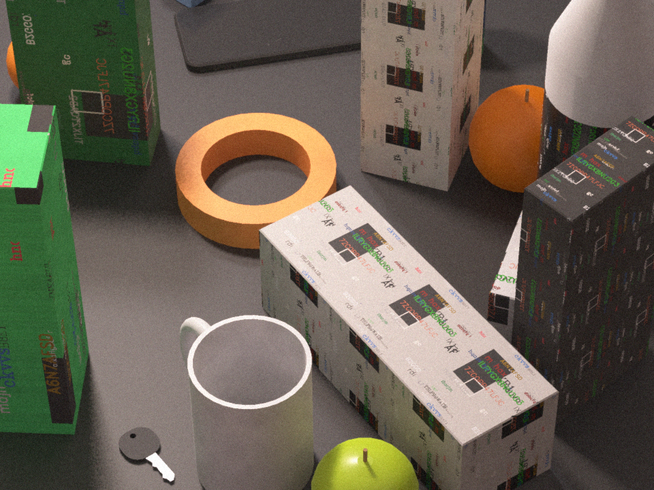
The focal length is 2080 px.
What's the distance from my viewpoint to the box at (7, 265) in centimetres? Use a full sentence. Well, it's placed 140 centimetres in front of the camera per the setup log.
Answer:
Seen from the camera, the box at (7, 265) lies at a depth of 140 centimetres.
